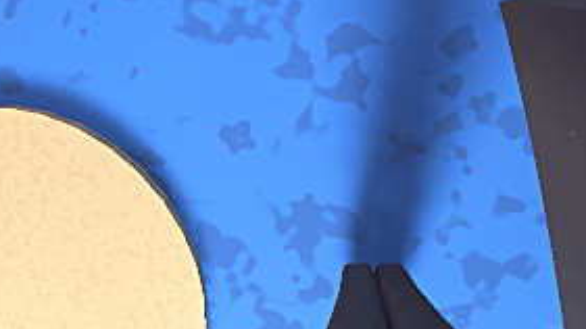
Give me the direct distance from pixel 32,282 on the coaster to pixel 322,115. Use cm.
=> Approx. 7.8cm.
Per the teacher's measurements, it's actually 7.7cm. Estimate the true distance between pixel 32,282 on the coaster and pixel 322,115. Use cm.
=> 7.7cm.
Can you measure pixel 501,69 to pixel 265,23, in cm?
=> Approx. 5cm.
